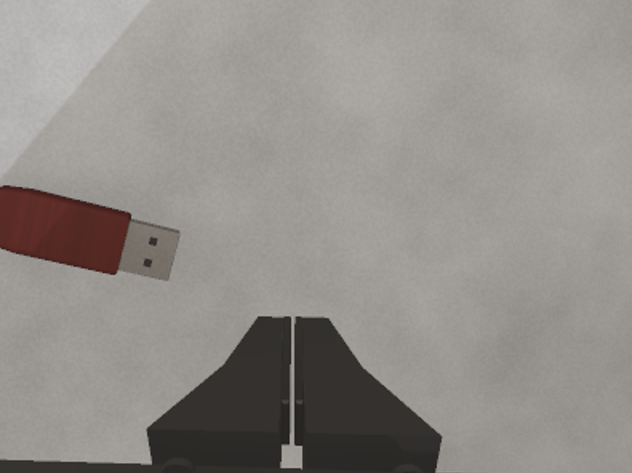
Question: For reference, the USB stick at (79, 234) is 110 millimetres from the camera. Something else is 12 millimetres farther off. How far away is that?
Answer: 122 millimetres

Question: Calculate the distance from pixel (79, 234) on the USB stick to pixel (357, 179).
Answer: 64 millimetres

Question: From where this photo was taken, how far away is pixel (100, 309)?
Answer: 121 millimetres

